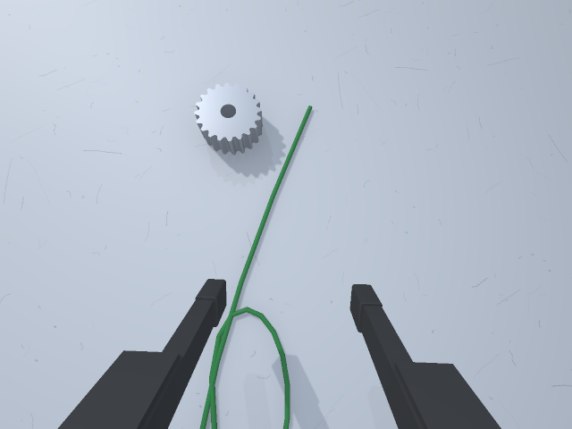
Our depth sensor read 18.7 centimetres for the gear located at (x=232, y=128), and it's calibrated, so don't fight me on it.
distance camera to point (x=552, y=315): 18.8 centimetres.
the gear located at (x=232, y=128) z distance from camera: 18.7 centimetres.
